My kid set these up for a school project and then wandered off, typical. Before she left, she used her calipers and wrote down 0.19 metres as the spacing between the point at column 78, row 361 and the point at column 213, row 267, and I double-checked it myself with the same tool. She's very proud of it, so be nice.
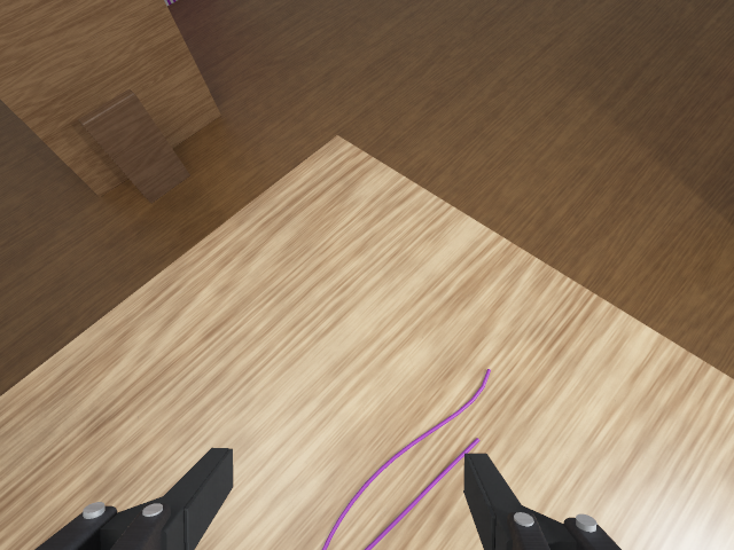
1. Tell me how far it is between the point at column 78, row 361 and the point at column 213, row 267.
0.19 metres
